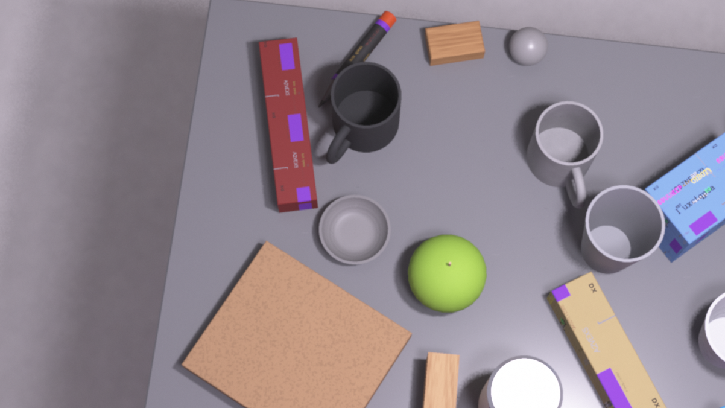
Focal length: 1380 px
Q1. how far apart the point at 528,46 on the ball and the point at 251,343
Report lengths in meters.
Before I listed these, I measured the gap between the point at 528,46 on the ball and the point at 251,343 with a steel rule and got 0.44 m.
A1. 0.44

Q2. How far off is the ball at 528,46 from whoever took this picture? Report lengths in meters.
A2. 1.5

